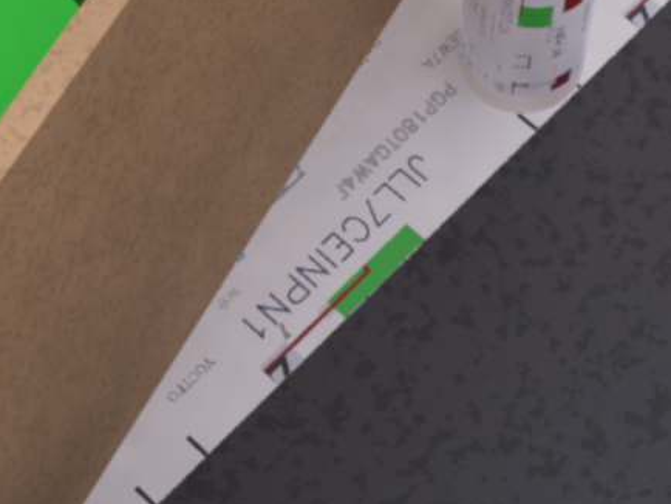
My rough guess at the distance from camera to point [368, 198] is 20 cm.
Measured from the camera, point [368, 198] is 68.8 cm away.
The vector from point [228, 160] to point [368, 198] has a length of 9.2 cm.
